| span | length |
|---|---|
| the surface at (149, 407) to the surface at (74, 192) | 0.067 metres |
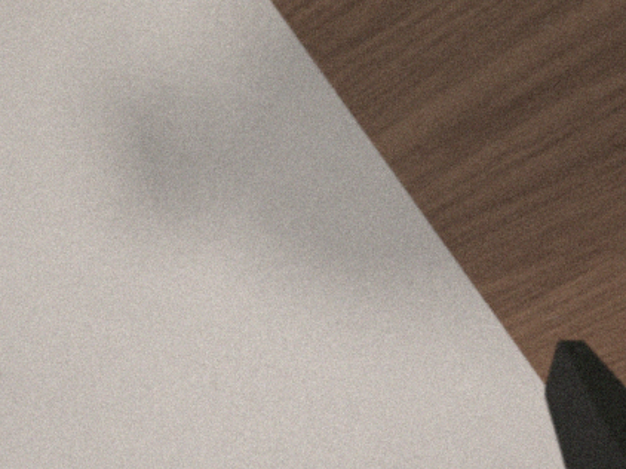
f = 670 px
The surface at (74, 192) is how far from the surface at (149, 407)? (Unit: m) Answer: 0.067
